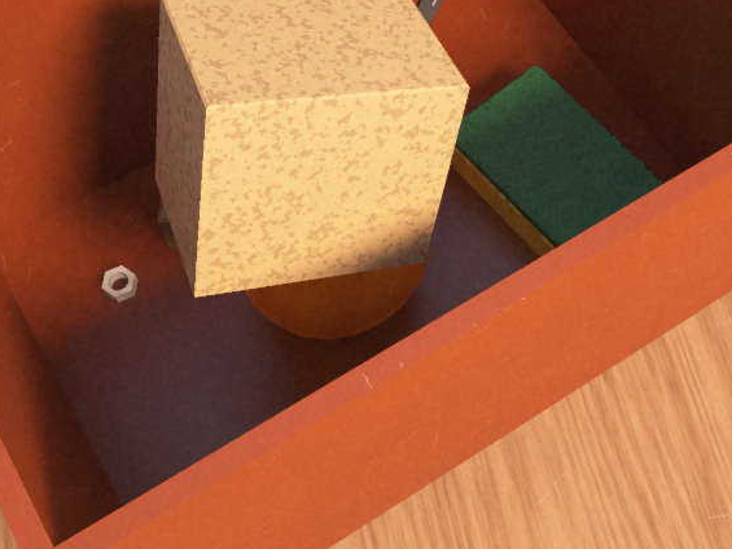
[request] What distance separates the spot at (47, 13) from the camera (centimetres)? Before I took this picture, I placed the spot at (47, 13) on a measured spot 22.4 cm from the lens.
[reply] It's 22.4 cm away.
